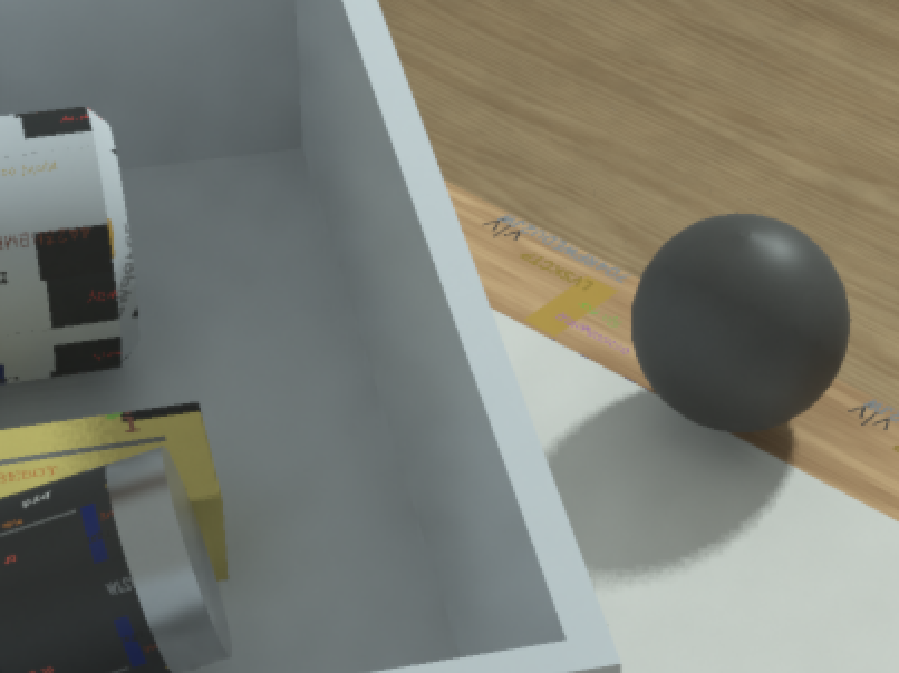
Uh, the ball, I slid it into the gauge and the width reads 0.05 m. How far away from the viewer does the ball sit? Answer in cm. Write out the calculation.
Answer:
Physical span ≈ 5.0 cm, as given
Edge pixels: (632, 323), (848, 323)
Span in pixels = 848 − 632 = 216 px
Focal length ≈ 3120 px
Distance = focal length × physical span ÷ span in pixels = 3120 × 5.0 ÷ 216 = 72.2 cm
